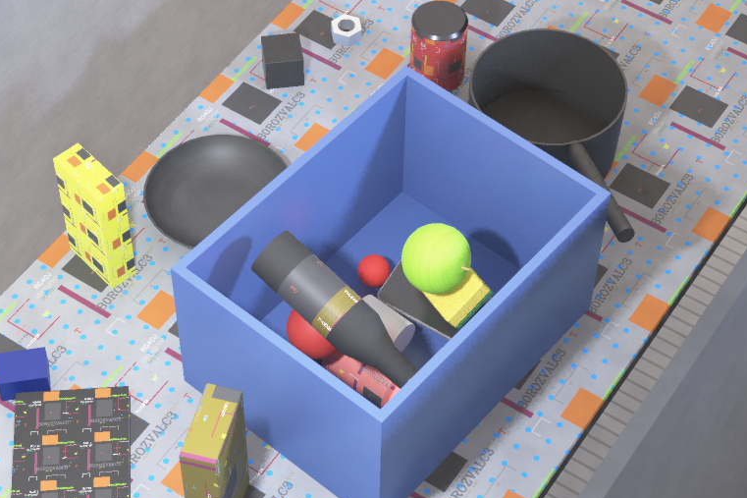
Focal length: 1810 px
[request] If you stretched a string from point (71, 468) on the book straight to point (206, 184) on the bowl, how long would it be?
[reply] The distance is about 0.45 m.
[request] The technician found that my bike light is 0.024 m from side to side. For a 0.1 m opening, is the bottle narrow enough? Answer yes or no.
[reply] yes
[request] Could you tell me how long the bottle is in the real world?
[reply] Approximately 0.21 m.
